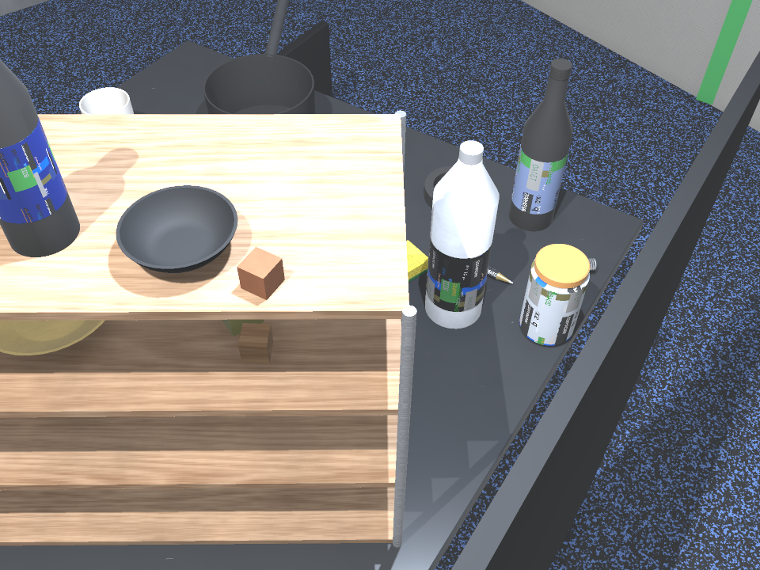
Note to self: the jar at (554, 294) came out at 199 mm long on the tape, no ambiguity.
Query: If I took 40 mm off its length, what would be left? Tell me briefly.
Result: Going by the figure you gave, it's 159 mm.
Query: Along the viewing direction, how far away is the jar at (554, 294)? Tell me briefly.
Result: The depth is 1389 mm.
